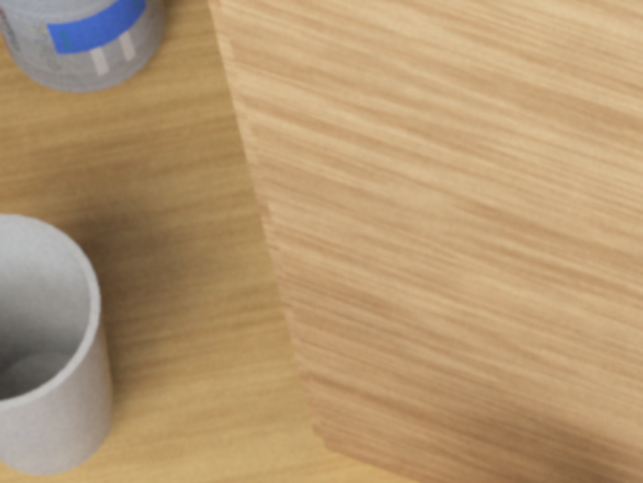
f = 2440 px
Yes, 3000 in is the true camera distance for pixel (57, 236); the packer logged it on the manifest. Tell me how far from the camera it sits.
About 33.6 in, going by the photo. Is 3000 in a typo?

